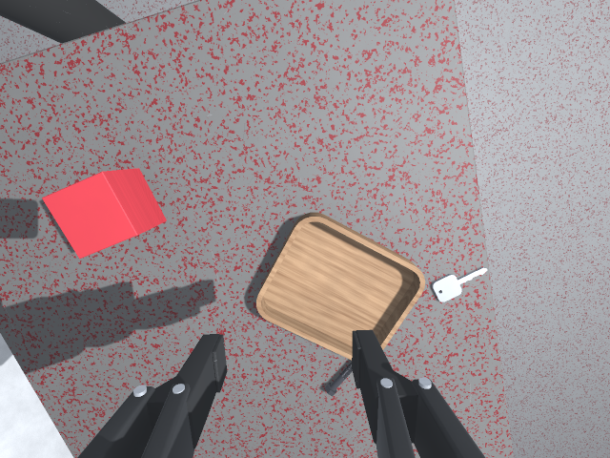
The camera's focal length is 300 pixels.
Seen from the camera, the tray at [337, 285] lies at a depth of 32.8cm.
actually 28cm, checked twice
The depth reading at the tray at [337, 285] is 28cm.
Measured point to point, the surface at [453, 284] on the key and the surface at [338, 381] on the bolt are 14.6cm apart.
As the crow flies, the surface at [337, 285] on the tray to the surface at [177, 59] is 23.1cm.
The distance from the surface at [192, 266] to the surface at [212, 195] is 7cm.
